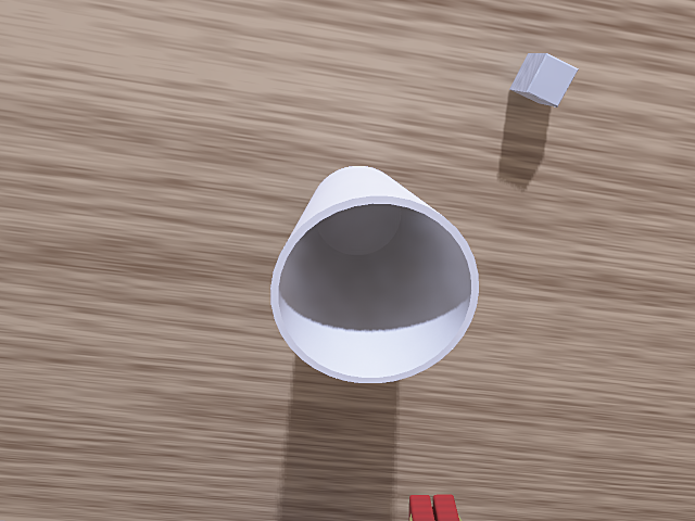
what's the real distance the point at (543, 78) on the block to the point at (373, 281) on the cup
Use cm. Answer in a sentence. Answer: My estimate is 13.8 centimetres.
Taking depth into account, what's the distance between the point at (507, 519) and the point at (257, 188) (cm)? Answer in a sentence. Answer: I'd say 33.7 centimetres.
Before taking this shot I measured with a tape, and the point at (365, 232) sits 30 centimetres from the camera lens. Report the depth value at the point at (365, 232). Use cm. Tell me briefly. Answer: 30 centimetres from the camera.
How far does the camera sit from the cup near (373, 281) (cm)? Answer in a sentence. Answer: That's 27.7 centimetres.
